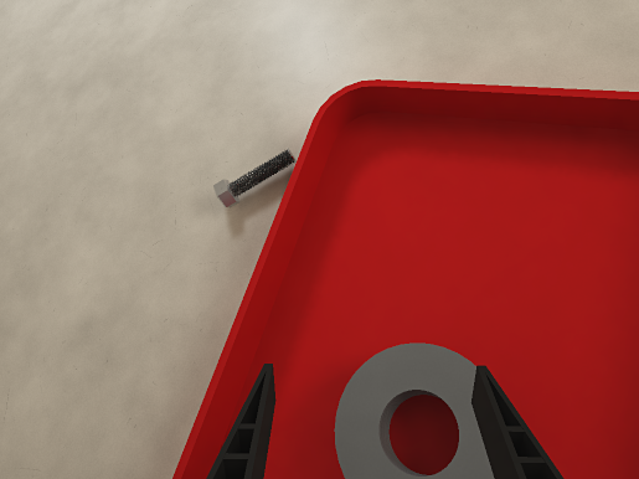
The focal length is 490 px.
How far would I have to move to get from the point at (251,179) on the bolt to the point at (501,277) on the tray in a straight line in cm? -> Close to 15.1 centimeters.
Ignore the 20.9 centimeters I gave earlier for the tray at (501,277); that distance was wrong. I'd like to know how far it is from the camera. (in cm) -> Maybe 22.6 centimeters.
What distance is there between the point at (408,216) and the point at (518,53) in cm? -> Just about 11.7 centimeters.
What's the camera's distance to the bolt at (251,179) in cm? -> Somewhere near 29.1 centimeters.
